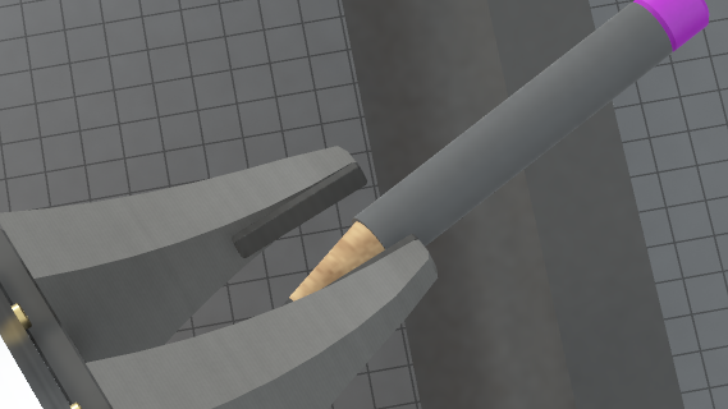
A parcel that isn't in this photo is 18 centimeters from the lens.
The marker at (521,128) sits 60 centimeters from the camera.
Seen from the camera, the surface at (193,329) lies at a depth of 144 centimeters.
